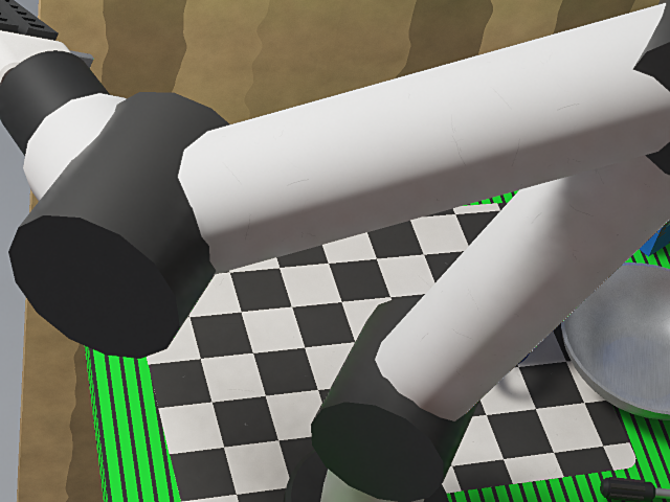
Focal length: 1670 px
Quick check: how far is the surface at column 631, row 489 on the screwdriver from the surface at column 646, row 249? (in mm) Between the surface at column 631, row 489 on the screwdriver and the surface at column 646, row 249, the distance is 277 mm.
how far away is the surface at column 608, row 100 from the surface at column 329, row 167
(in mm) Taking depth into account, the surface at column 329, row 167 and the surface at column 608, row 100 are 143 mm apart.
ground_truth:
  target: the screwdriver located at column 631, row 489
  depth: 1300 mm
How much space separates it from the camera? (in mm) The z-distance from the camera to the screwdriver located at column 631, row 489 is 1300 mm.
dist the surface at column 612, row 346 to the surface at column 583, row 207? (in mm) Straight-line distance, the surface at column 612, row 346 to the surface at column 583, row 207: 520 mm.
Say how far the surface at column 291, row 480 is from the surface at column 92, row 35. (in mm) Going straight from the surface at column 291, row 480 to the surface at column 92, row 35 covers 543 mm.
